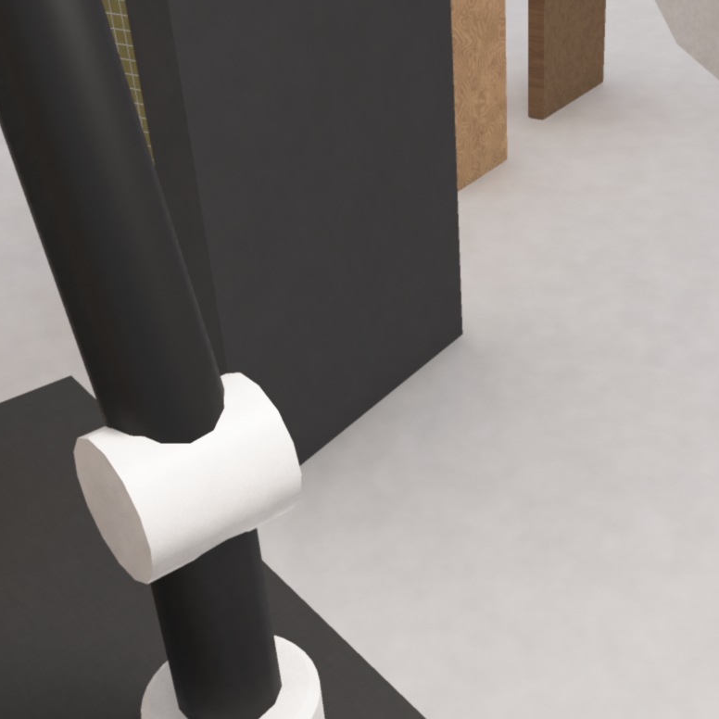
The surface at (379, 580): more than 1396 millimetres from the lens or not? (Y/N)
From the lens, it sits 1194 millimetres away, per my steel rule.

N.

